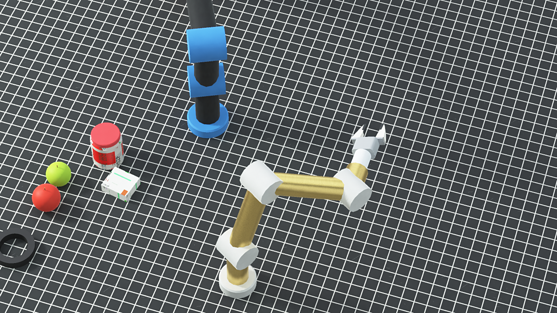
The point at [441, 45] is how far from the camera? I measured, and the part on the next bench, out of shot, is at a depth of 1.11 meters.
4.49 meters

